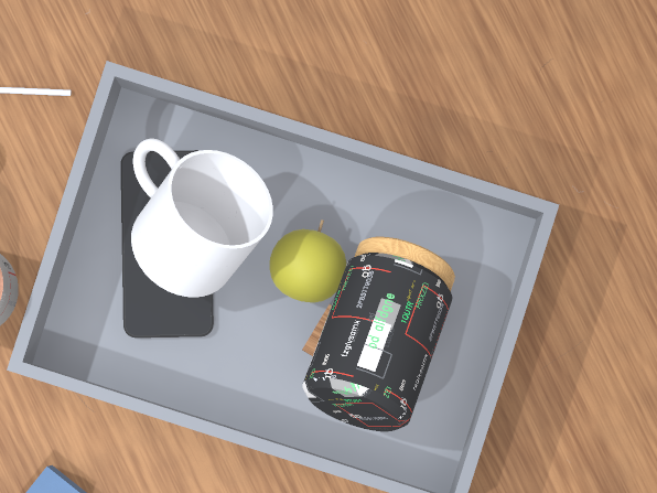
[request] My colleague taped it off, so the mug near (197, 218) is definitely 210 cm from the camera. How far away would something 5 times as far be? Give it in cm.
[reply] 1050 cm
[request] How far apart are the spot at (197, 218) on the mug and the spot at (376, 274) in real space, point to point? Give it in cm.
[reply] around 17 cm
